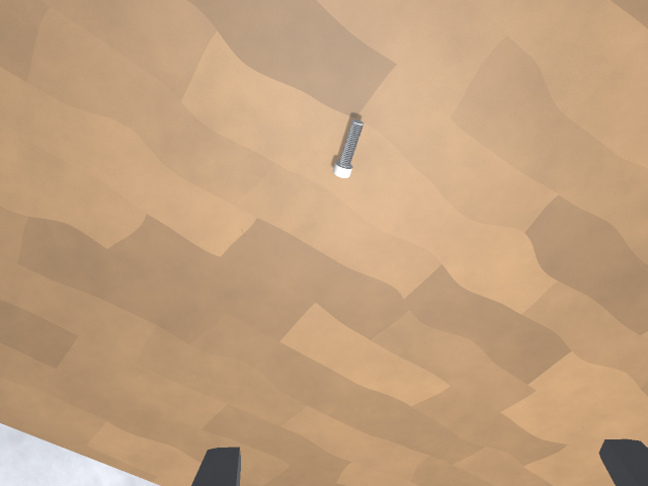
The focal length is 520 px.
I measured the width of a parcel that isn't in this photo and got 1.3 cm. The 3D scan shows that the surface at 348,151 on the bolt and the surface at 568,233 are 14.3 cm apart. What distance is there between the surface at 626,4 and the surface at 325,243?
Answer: ~18.7 cm
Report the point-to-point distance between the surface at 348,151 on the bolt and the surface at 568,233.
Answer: 14.3 cm
